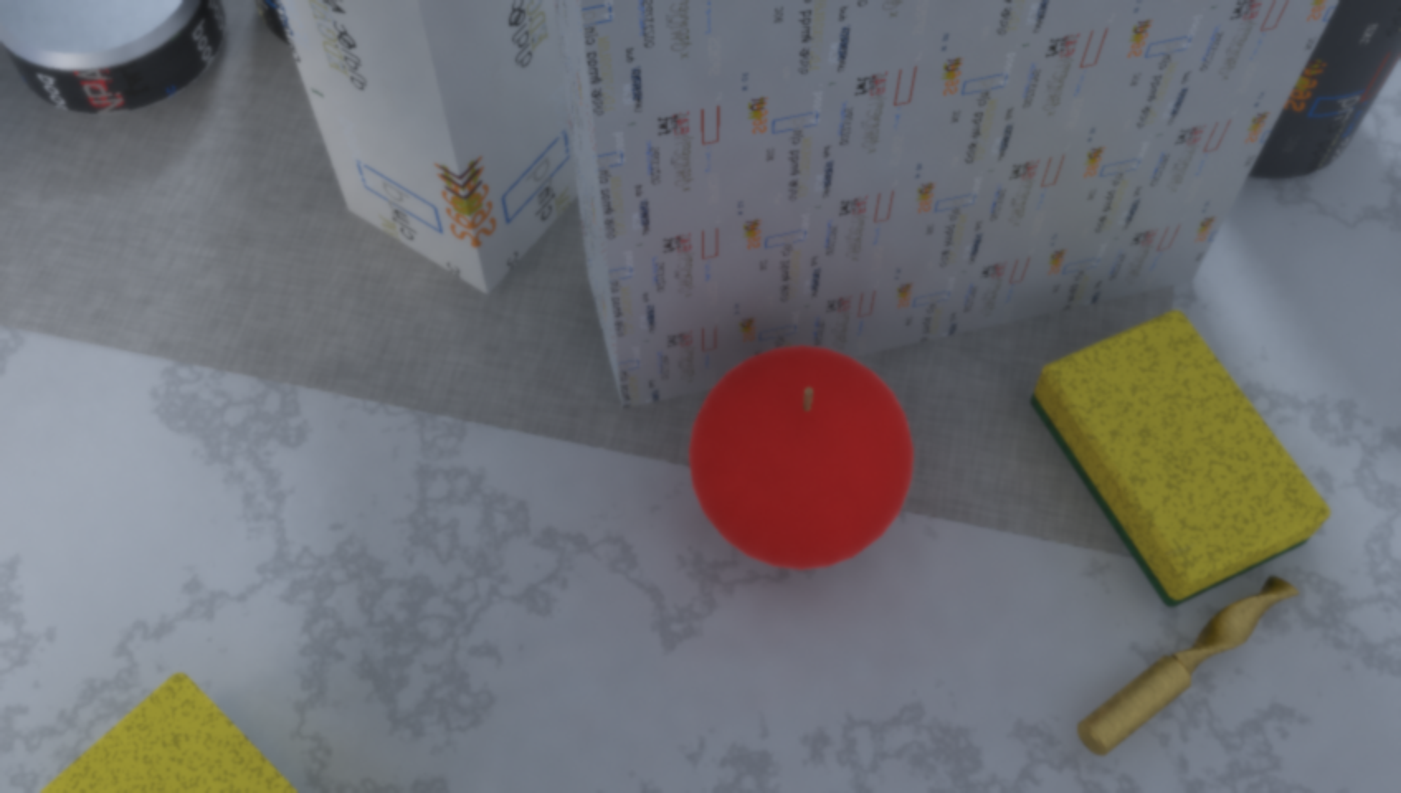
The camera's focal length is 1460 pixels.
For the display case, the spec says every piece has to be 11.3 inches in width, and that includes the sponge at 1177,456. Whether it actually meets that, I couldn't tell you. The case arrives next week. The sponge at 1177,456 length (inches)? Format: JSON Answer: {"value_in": 3.5}
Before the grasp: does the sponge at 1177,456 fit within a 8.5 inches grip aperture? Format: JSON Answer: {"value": true}
